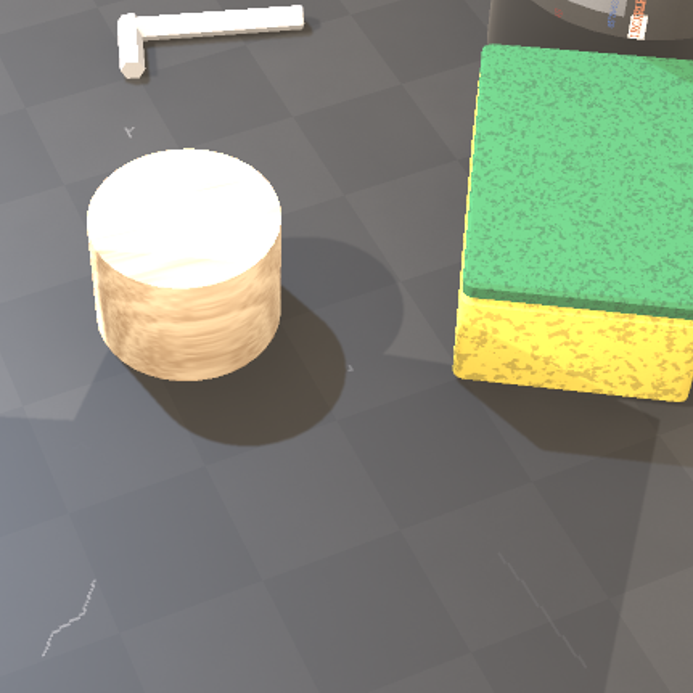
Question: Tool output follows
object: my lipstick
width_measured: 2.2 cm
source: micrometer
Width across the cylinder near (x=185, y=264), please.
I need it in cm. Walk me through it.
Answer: Depth ≈ 48.3 cm
Edges: (92, 265), (280, 265)
Size in pixels = 280 − 92 = 188 px
Focal length ≈ 1800 px
Actual size = depth × size in pixels ÷ focal length = 48.3 × 188 ÷ 1800 = 5.0 cm
